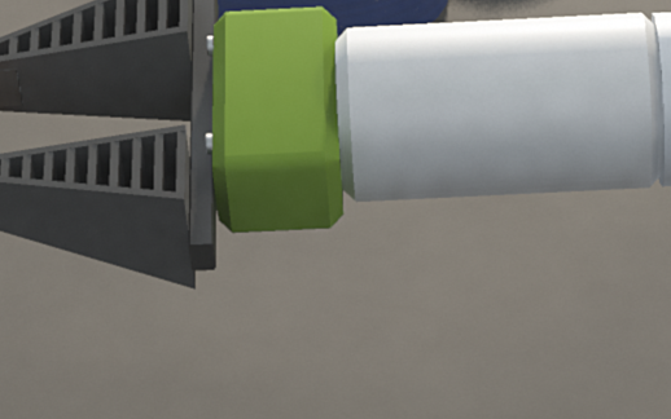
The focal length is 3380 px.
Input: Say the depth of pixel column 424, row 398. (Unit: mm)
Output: 901 millimeters.
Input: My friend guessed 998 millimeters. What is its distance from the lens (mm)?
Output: 901 millimeters.
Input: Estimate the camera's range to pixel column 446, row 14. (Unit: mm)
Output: 1085 millimeters.
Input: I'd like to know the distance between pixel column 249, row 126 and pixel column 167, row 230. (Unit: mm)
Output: 33 millimeters.
